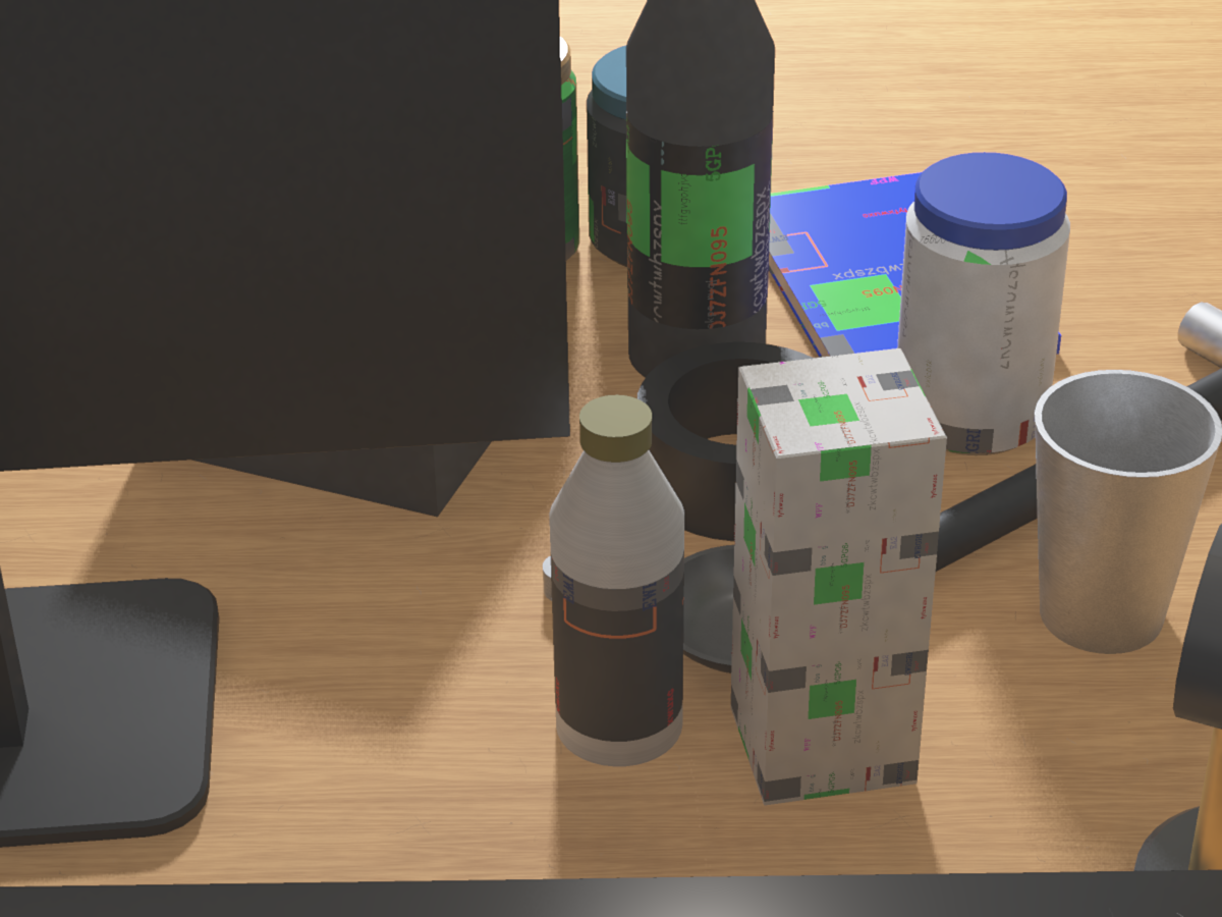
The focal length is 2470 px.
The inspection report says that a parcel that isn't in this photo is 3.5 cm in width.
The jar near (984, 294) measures 7.9 cm across.
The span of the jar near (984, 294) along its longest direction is 15.5 cm.
